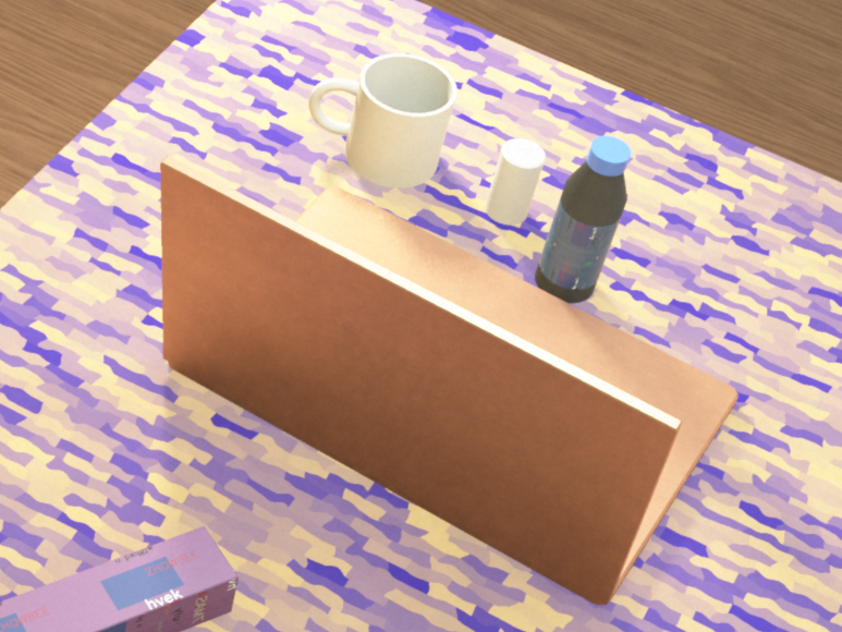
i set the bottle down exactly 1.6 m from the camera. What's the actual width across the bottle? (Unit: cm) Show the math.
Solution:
Distance ≈ 160.0 cm (as stated)
Edges: (557, 208), (616, 228)
Size in pixels = √((616 - 557)² + (228 - 208)²) = 62 px
Focal length ≈ 1940 px
Physical size = distance × size in pixels / focal length = 160.0 × 62 / 1940 = 5.1 cm
